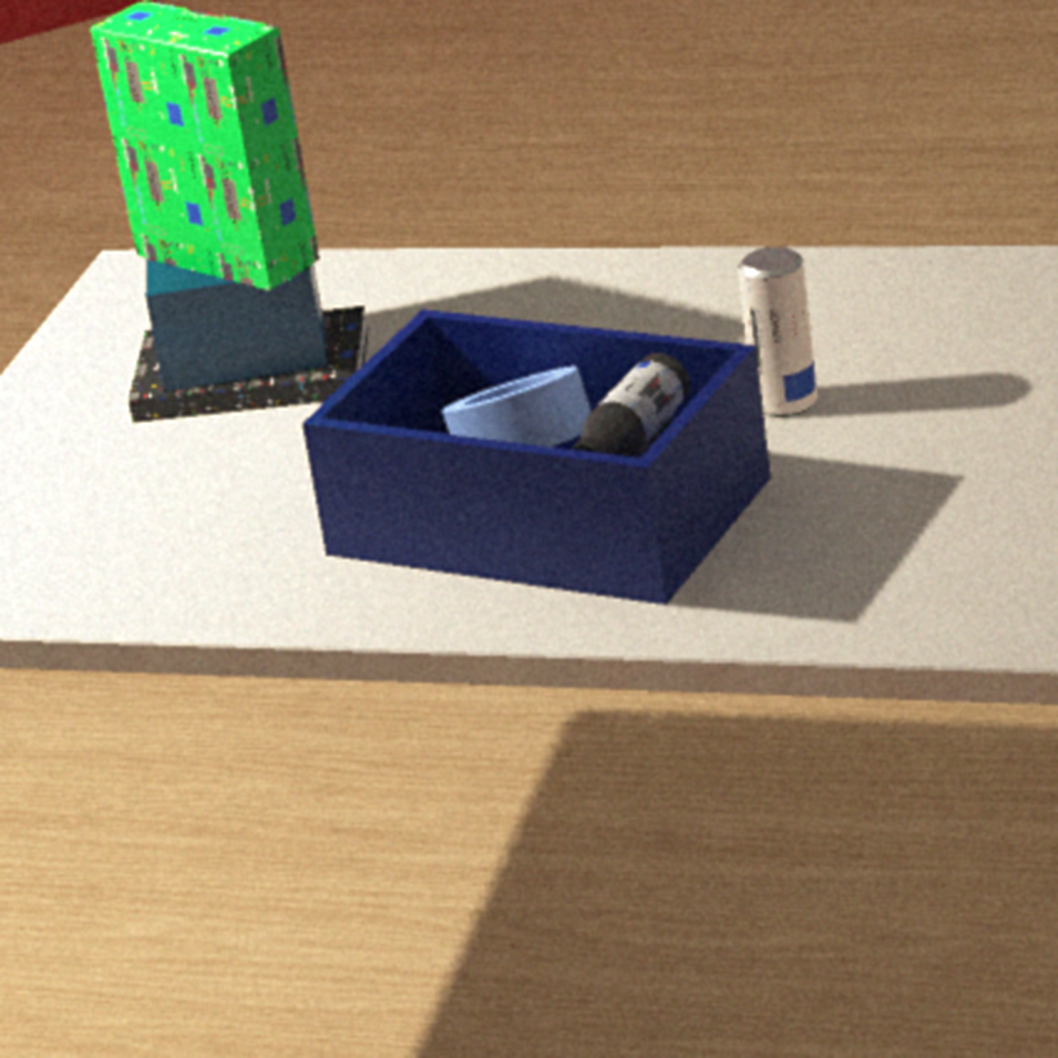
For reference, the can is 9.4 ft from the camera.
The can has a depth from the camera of 9.4 ft.
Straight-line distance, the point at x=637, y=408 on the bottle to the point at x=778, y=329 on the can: 0.7 ft.
